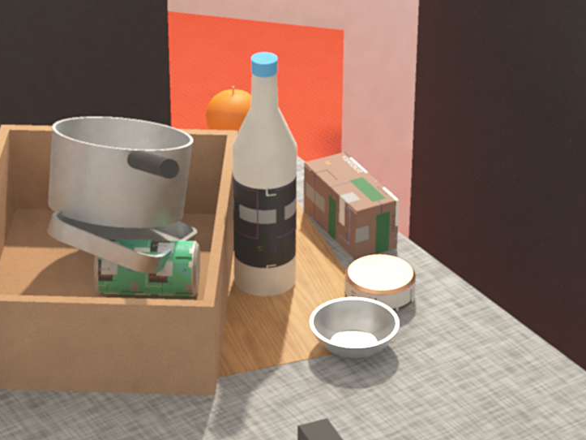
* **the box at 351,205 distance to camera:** 2.47 m.
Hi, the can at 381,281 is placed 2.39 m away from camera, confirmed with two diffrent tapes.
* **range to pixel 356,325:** 2.36 m.
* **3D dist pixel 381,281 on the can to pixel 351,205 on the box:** 0.13 m.
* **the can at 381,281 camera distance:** 2.39 m.
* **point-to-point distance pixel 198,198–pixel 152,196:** 0.21 m.
